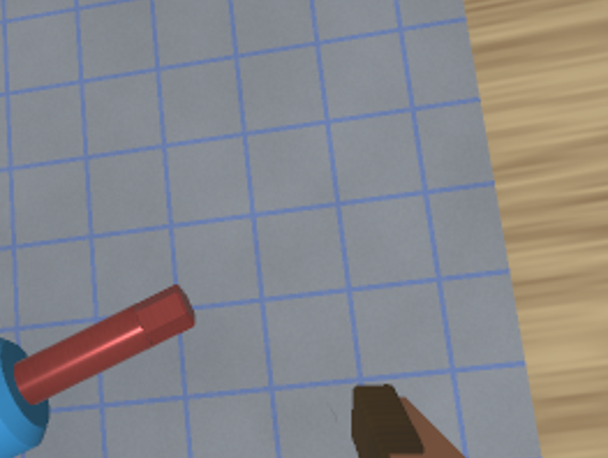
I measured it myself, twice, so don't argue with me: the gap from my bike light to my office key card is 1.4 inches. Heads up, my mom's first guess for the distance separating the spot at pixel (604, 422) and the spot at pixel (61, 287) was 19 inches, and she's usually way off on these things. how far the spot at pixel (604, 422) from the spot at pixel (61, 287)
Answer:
~4.8 inches
